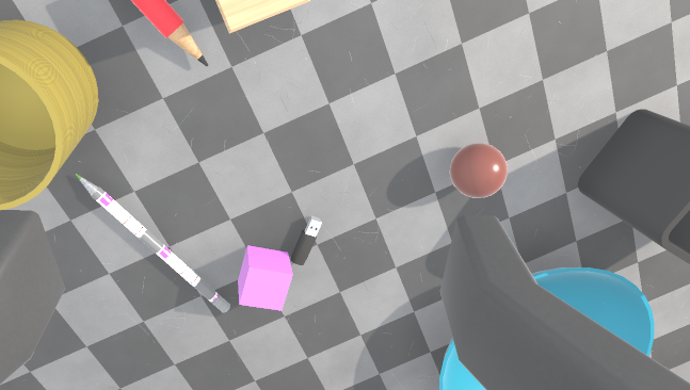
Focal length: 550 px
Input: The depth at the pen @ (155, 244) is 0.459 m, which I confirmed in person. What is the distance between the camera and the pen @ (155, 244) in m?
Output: 0.459
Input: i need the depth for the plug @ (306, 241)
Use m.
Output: 0.485
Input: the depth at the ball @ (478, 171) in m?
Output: 0.456
